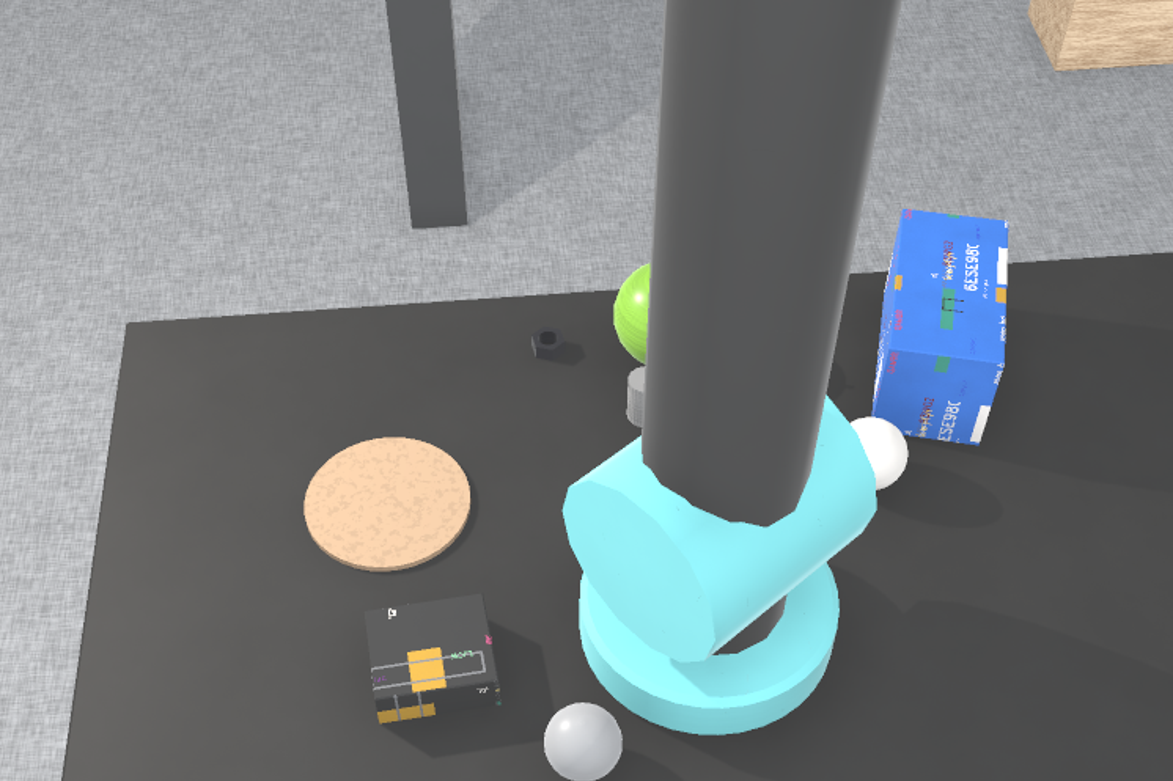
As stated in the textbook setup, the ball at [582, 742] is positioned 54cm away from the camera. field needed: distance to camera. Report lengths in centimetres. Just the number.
54

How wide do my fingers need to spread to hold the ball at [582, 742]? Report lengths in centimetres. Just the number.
2.8

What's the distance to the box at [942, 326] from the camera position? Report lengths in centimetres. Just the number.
63.1

